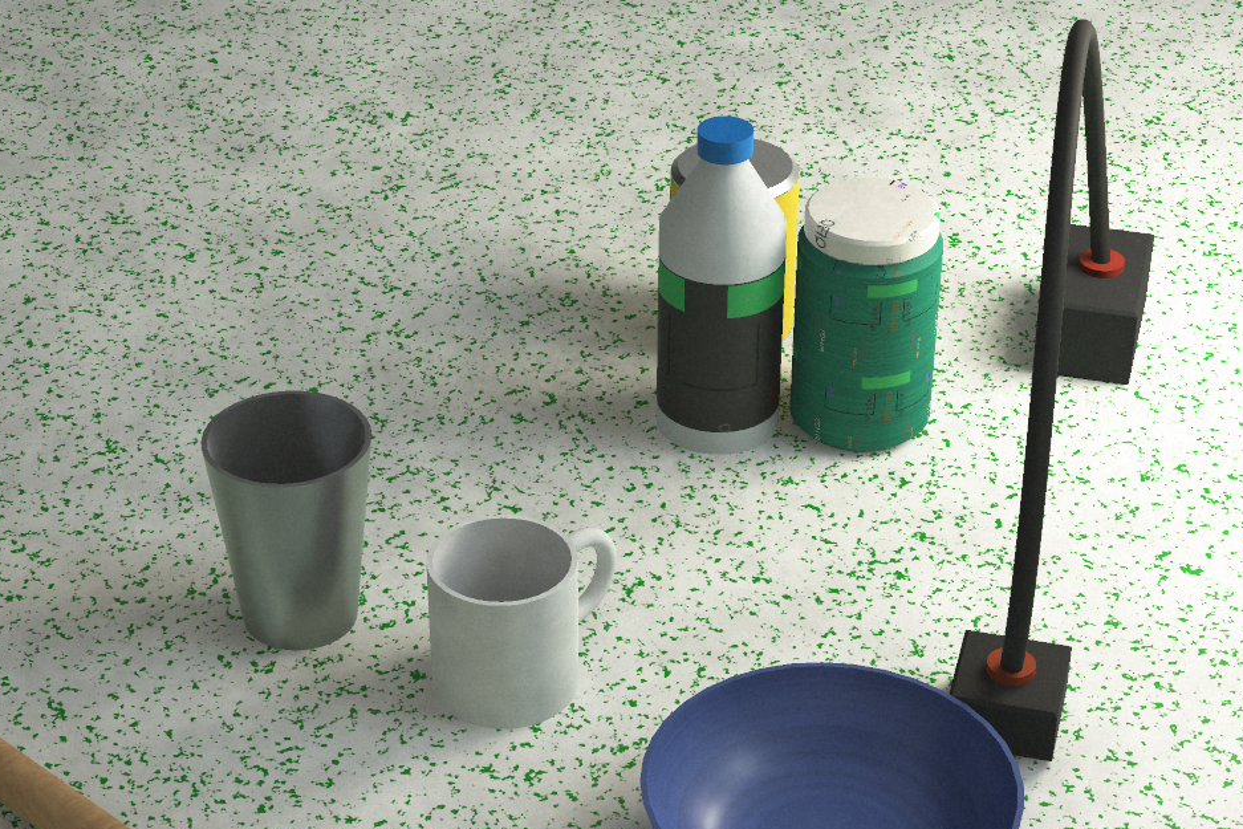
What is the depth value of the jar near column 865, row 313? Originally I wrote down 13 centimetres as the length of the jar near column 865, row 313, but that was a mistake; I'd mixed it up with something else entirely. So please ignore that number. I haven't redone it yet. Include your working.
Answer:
Physical size: about 15.1 cm
Edge pixels: (860, 451), (873, 178)
Apparent size = sqrt((873 - 860)^2 + (451 - 178)^2) = 273 px
Focal length: about 2850 px
Depth = focal length * physical size / apparent size = 2850 * 15.1 / 273 = 157.6 cm
